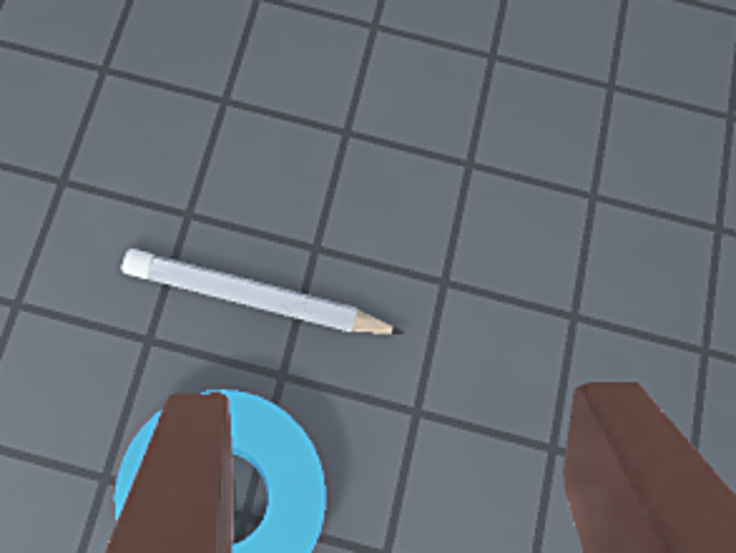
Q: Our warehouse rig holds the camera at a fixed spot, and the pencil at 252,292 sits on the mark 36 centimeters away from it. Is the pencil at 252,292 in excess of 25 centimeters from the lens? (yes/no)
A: Yes.
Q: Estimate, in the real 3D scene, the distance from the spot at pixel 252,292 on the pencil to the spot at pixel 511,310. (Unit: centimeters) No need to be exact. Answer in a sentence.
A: The direct distance between the spot at pixel 252,292 on the pencil and the spot at pixel 511,310 works out to 10 centimeters.
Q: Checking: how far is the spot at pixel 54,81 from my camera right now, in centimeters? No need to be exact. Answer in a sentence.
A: The distance from the camera to the spot at pixel 54,81 is 38 centimeters.
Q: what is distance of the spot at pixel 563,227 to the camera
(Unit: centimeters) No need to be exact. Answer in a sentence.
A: The range from the camera to the spot at pixel 563,227 is 39 centimeters.
